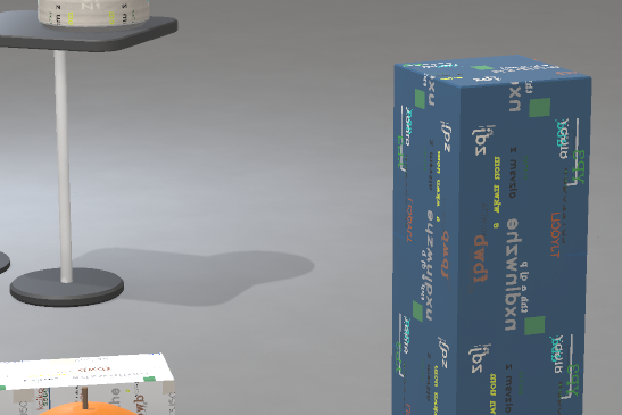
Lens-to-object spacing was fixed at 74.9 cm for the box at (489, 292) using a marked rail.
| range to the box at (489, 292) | 74.9 cm |
